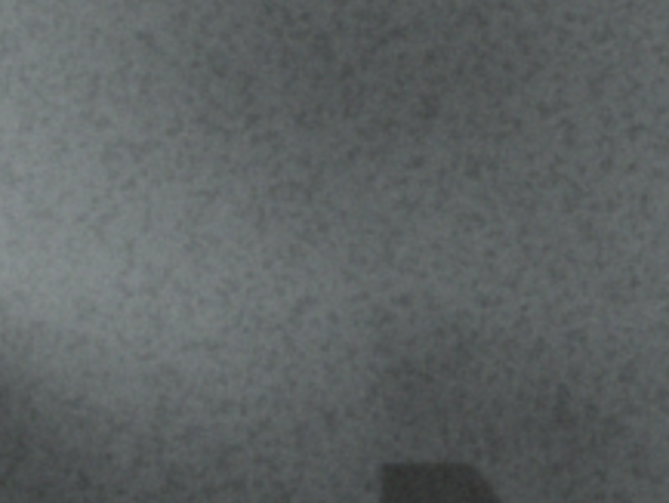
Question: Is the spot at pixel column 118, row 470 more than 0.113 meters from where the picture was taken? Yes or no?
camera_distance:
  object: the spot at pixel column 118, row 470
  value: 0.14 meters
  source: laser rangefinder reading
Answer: Yes

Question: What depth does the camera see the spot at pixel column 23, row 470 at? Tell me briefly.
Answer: It's 0.137 meters away.

